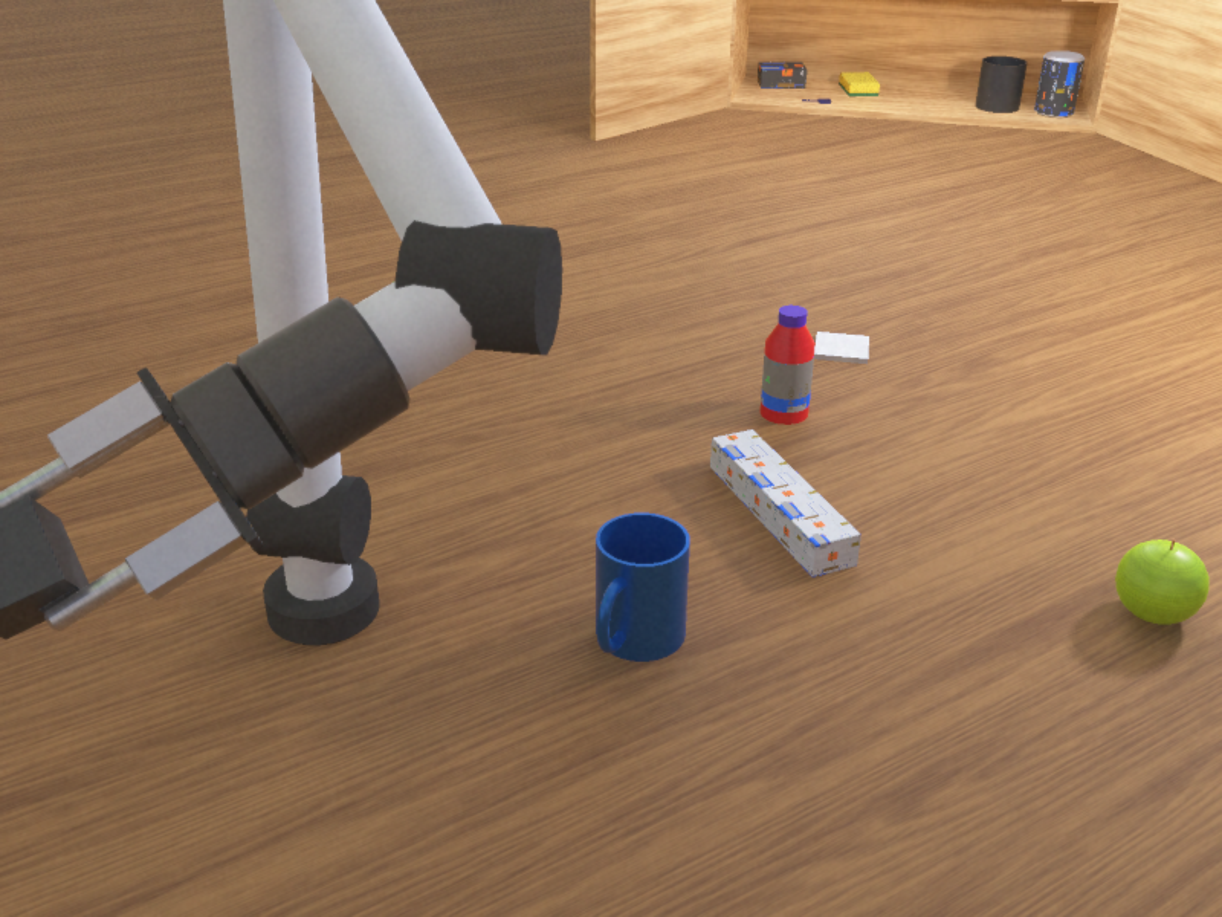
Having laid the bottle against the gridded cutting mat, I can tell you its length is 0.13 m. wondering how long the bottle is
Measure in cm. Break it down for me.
Real span = 13.0 cm, as given
So the length is 13.0 cm.
